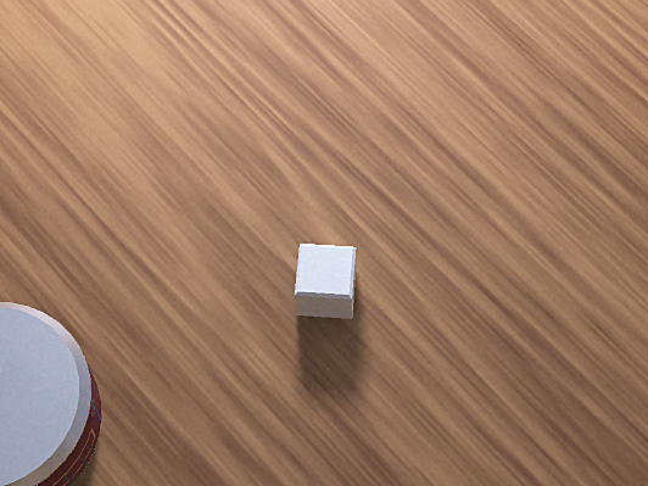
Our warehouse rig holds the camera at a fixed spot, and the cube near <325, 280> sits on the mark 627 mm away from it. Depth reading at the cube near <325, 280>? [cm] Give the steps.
Depth = 62.7 cm (from the question)
There's nothing to calculate: the depth is 62.7 cm.
